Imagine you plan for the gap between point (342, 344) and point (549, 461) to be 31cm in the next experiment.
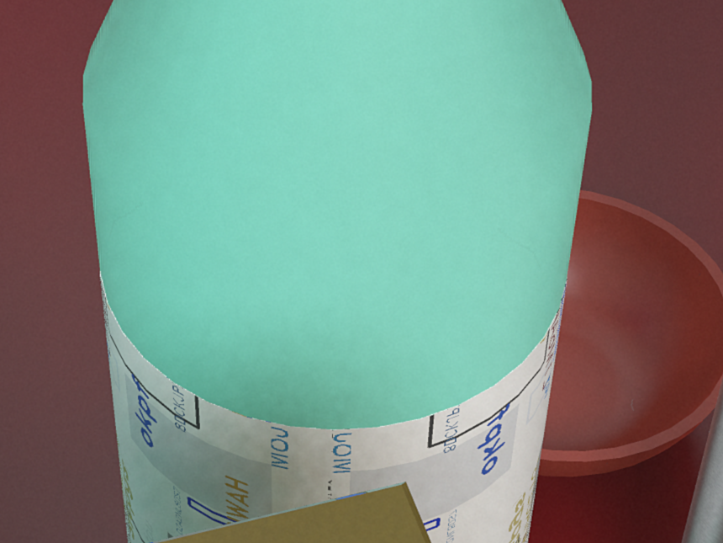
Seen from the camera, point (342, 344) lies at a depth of 27.2cm.
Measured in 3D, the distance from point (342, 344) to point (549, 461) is 17.4cm.
